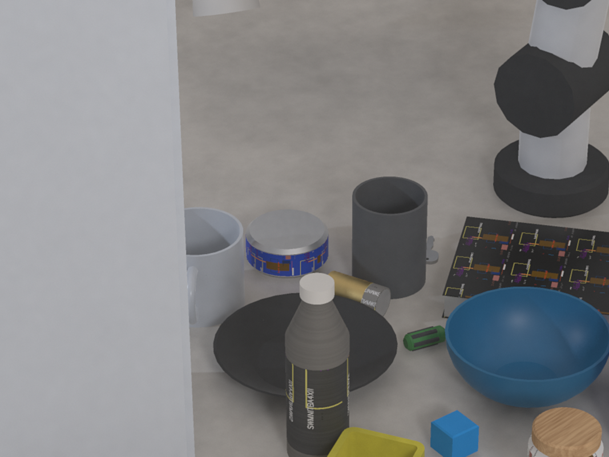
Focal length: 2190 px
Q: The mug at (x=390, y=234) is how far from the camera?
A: 2.15 meters
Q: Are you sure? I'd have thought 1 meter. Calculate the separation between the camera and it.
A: 2.15 meters
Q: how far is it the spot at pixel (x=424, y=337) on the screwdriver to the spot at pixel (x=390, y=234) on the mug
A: 0.11 meters
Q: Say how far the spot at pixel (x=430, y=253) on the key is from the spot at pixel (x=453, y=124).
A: 0.28 meters
